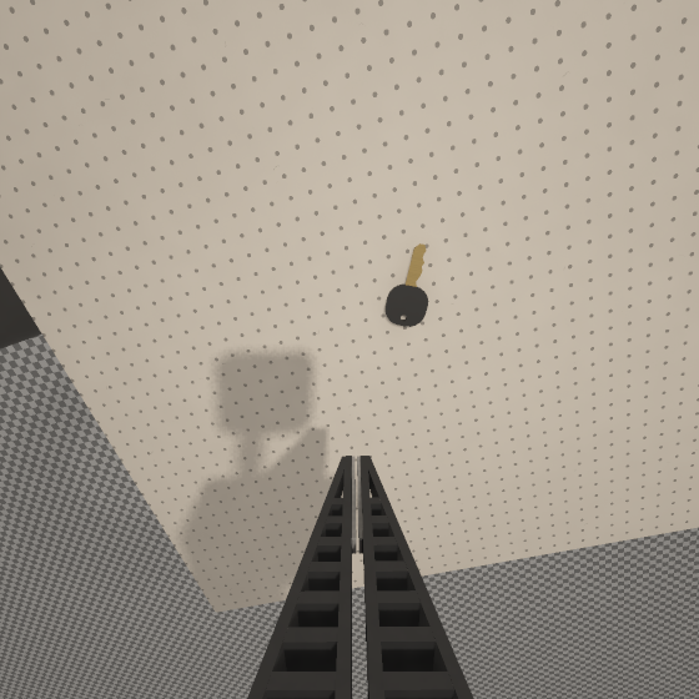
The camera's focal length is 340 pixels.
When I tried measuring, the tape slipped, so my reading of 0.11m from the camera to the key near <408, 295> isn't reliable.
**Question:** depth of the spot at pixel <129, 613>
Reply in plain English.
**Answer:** Somewhere near 1.494m.

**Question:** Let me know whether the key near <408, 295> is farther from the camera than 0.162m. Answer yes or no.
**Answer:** yes

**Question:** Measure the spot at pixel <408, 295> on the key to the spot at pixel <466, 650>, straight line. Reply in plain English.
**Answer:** My estimate is 2.033m.

